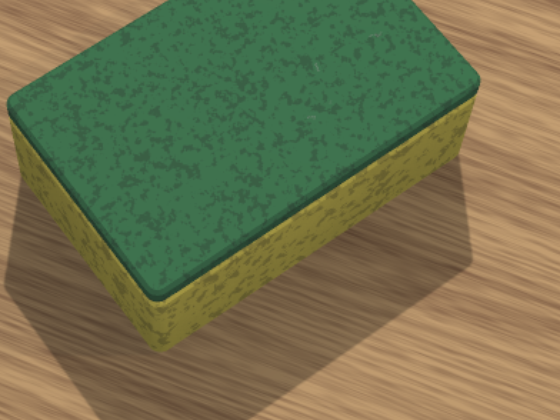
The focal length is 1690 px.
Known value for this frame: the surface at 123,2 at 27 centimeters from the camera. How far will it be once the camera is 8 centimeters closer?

19 centimeters.

